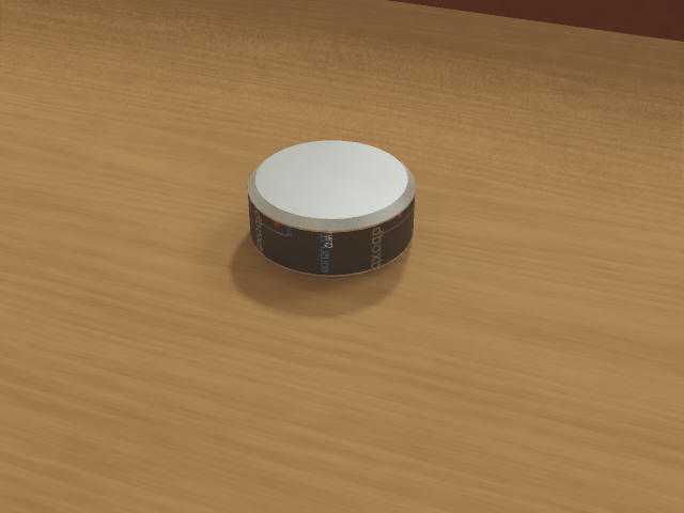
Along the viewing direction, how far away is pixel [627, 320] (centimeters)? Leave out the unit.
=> 46.9
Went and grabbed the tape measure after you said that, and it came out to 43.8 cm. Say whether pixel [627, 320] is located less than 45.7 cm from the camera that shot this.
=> yes
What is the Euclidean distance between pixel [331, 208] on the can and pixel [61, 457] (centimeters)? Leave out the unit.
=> 15.9
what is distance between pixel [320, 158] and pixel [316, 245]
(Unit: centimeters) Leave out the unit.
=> 5.8
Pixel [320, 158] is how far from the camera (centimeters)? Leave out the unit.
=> 48.7
